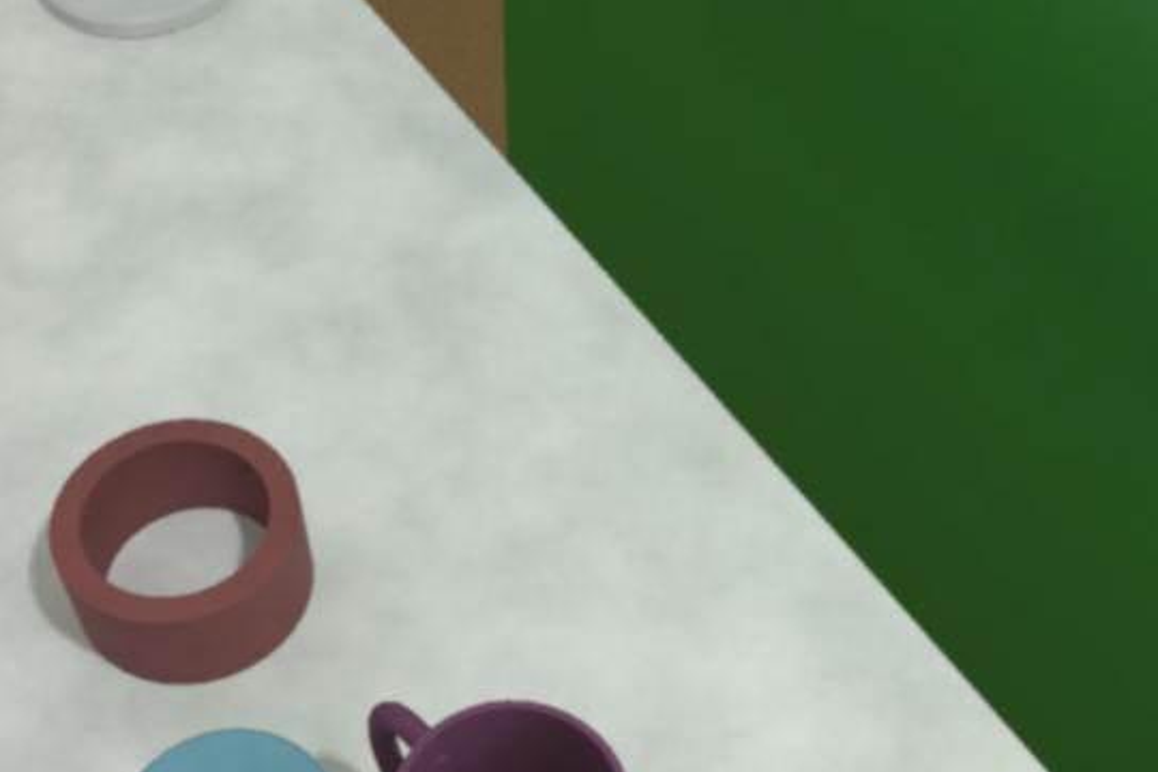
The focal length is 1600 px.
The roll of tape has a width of 3.8 in.
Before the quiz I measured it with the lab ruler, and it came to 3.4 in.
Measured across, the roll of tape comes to 3.4 in.
